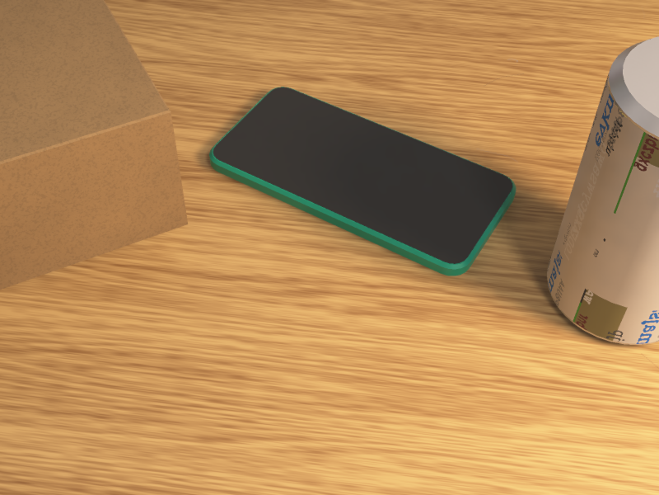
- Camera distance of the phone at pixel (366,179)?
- The phone at pixel (366,179) sits about 45 cm away.
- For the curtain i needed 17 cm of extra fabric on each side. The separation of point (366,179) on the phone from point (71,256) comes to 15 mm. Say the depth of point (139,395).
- Looks like 37.6 cm.
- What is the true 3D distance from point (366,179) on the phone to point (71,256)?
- It looks closer to 14.8 cm, so I'd double-check that 15 mm.
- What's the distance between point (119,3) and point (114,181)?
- About 20.6 cm.
